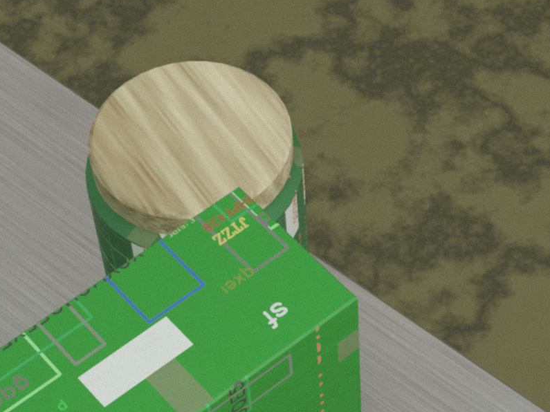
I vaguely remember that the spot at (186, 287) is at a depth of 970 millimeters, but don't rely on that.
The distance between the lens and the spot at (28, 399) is 559 millimeters.
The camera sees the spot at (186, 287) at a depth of 581 millimeters.
